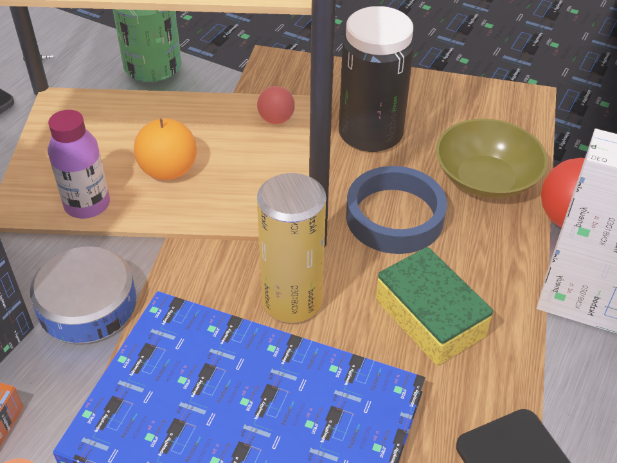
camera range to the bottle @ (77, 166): 755 millimeters.
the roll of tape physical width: 91 millimeters.
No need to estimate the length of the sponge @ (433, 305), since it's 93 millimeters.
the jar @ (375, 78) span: 144 millimeters.
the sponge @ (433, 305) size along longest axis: 93 millimeters.
